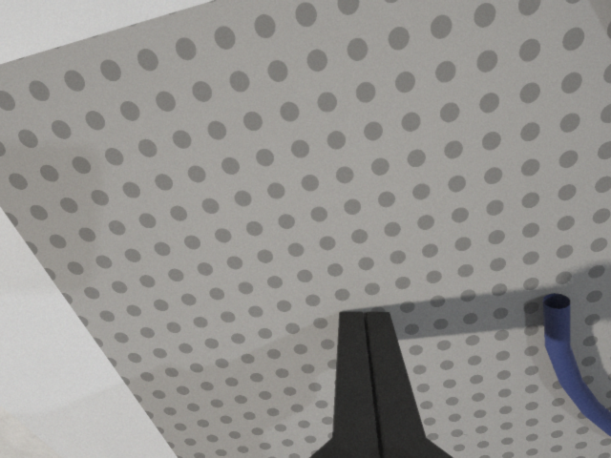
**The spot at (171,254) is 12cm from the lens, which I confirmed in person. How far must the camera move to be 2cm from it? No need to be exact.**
10cm.

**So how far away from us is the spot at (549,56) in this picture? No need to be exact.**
Approx. 9cm.

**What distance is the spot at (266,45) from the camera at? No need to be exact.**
Approx. 9cm.

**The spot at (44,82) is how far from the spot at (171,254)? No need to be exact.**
Approx. 5cm.

